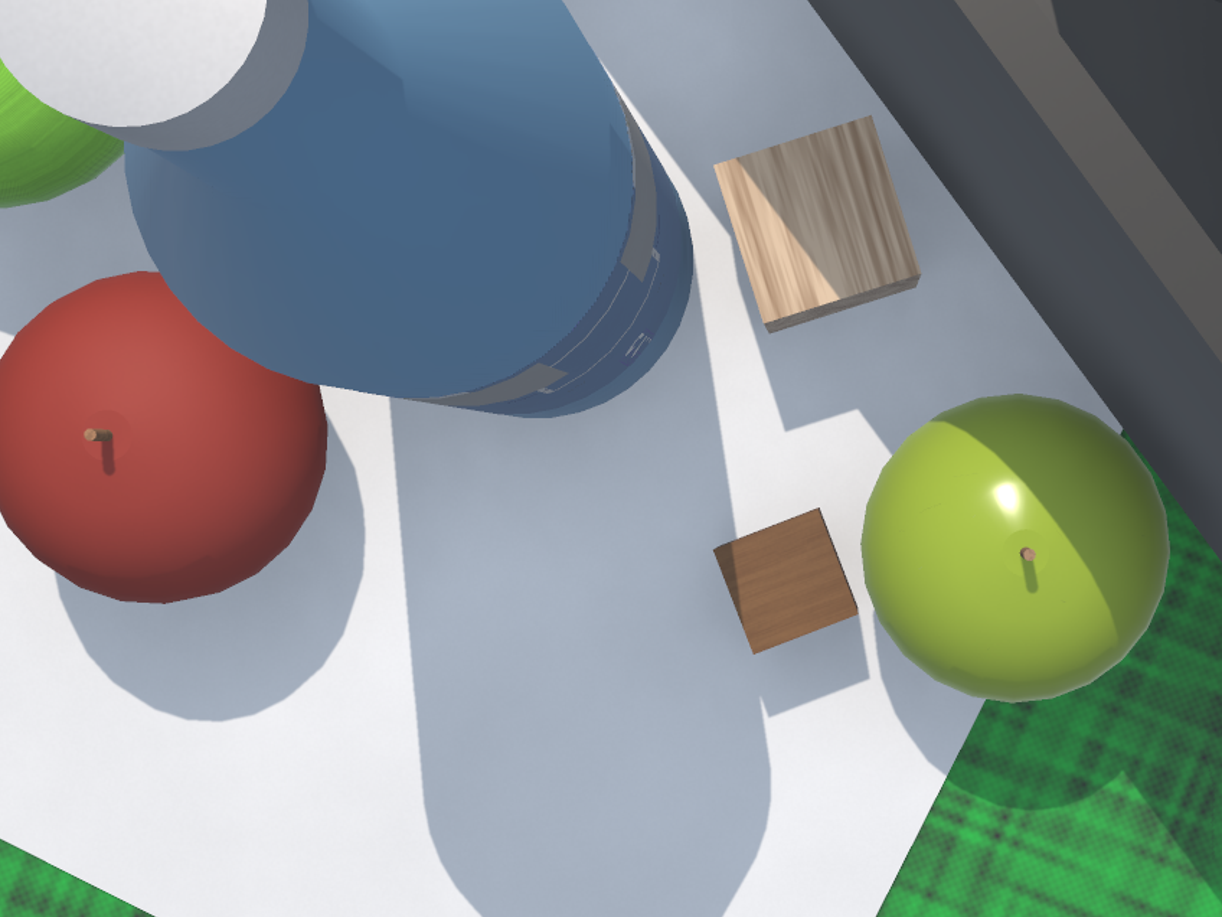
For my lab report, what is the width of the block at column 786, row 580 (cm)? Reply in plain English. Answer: Maybe 2.6 centimeters.
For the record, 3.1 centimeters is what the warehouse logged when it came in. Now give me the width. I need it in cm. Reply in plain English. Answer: That's given as 3.1 centimeters.
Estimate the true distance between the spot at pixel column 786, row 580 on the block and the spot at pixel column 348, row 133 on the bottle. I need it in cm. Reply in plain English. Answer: It comes to 29.2 centimeters.
